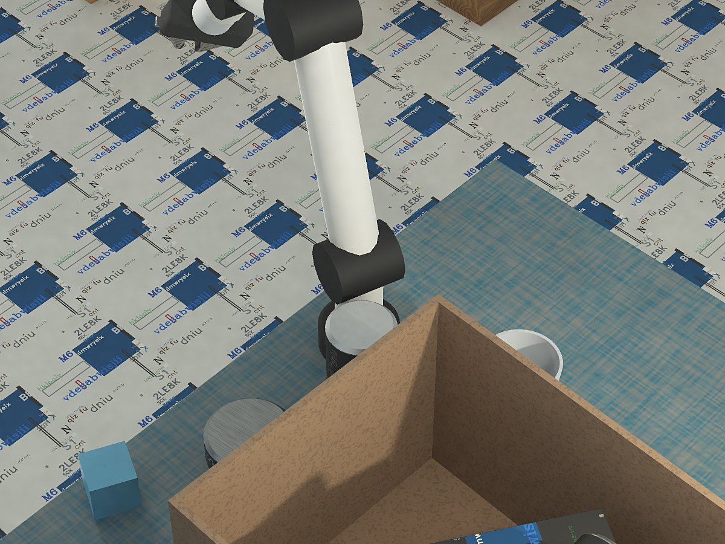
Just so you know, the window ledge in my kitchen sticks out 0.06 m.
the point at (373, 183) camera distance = 2.79 m
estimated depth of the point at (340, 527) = 1.58 m
